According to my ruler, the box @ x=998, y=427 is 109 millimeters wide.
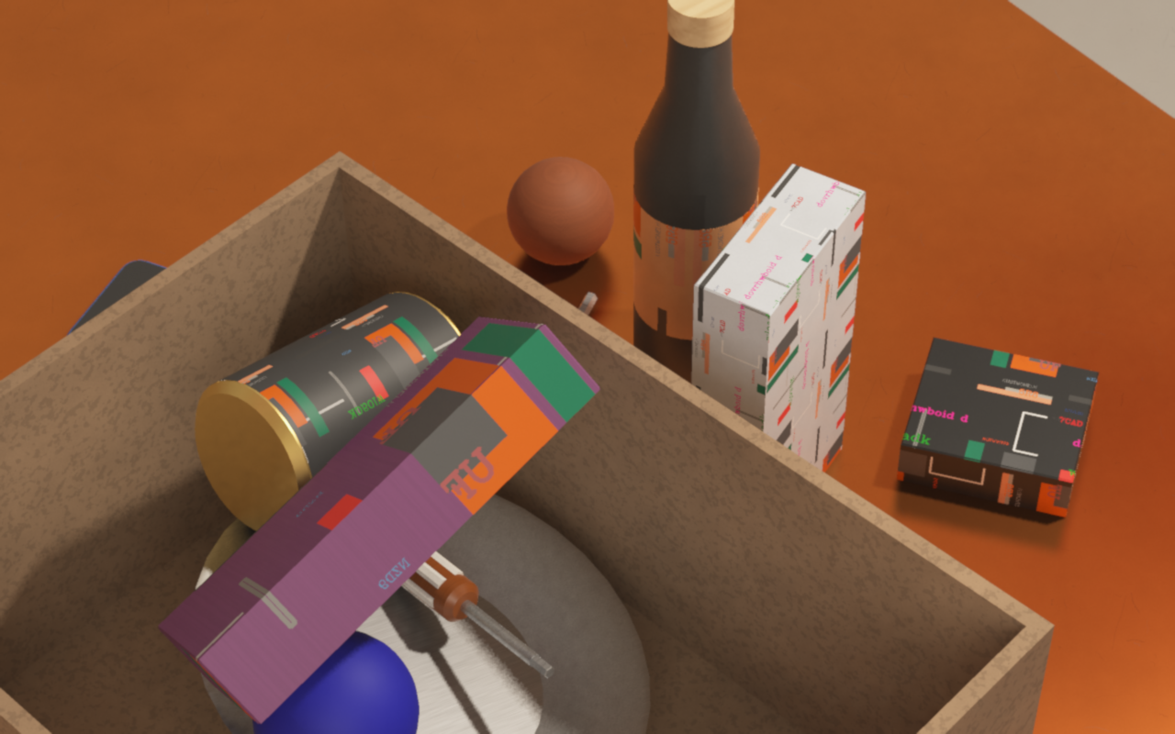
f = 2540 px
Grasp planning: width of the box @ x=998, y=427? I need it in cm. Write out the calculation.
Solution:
Actual span = 10.9 cm (as stated)
Answer: 10.9 cm
